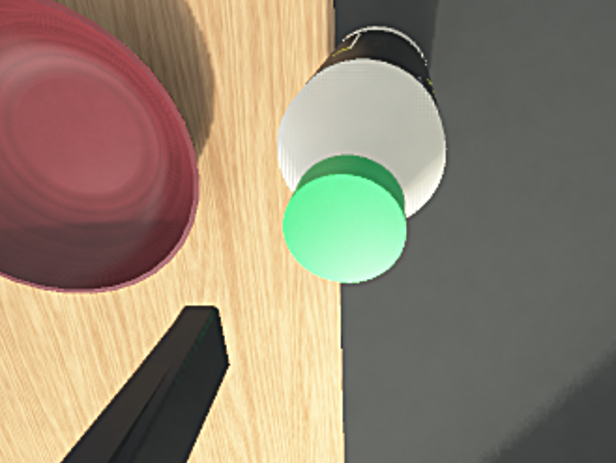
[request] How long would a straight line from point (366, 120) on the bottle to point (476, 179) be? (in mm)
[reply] 177
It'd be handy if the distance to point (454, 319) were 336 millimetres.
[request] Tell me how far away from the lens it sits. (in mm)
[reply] 343
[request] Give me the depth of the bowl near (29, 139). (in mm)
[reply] 324
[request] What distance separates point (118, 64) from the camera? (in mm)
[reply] 279
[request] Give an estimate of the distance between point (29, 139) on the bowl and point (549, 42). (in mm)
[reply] 312
